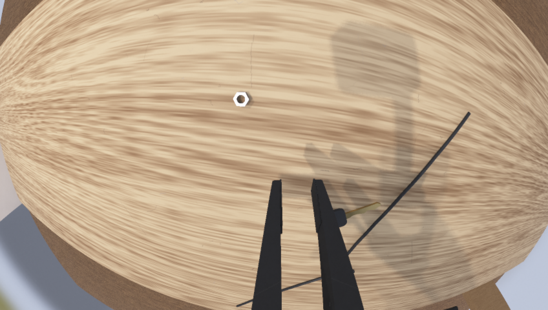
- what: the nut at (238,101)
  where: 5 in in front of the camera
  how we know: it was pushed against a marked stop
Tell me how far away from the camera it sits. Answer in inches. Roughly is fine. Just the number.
5
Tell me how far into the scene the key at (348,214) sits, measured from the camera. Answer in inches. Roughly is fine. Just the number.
6
